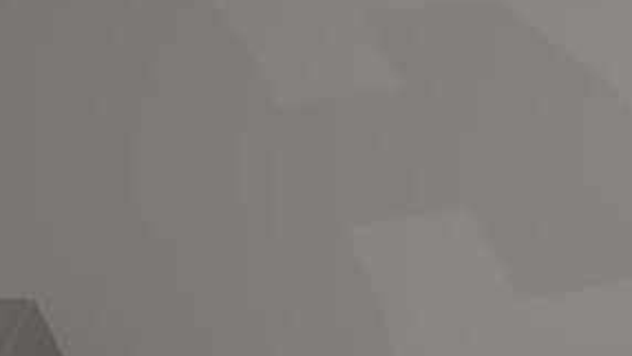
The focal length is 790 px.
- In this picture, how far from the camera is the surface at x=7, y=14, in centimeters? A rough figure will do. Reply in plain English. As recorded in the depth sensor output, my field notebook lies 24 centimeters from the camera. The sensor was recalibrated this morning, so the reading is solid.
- Its depth is about 14 centimeters.
